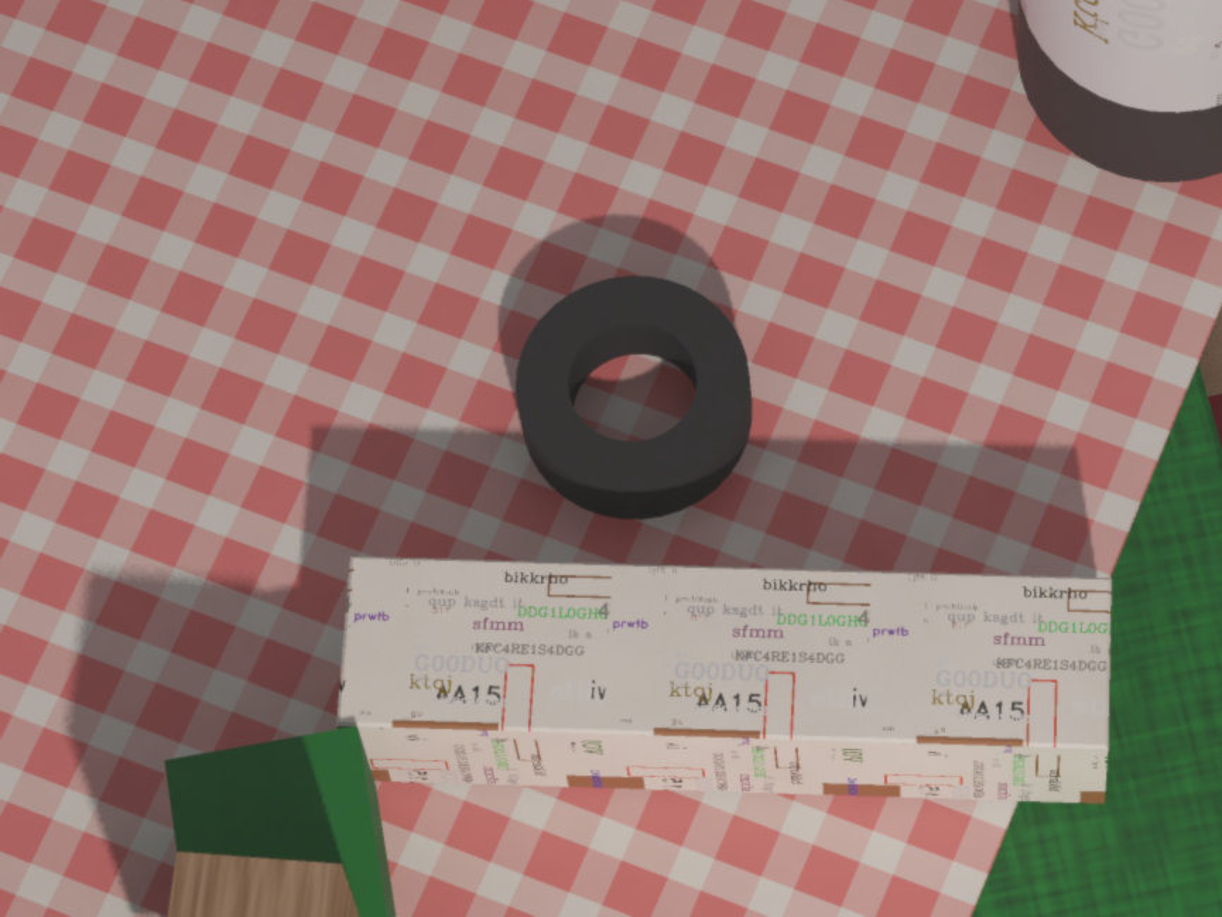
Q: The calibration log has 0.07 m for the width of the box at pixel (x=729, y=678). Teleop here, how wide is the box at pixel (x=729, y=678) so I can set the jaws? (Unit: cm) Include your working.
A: True size ~ 7.0 cm (as stated)
So the width is 7.0 cm.
